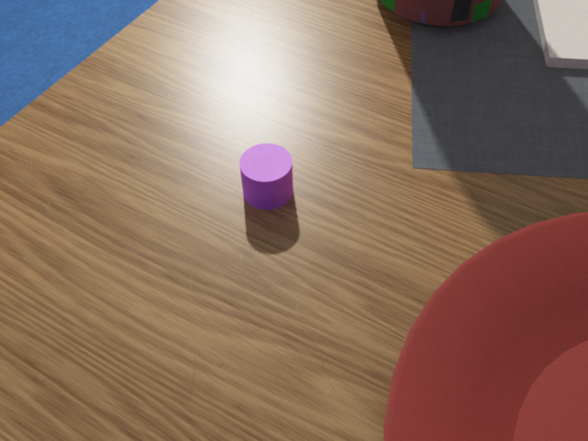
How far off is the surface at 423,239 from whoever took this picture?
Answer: about 29.5 centimeters
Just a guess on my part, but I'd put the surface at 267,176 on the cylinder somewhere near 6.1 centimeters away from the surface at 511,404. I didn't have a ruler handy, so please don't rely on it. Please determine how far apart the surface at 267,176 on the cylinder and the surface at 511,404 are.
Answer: about 14 centimeters
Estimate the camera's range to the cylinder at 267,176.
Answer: about 29.4 centimeters
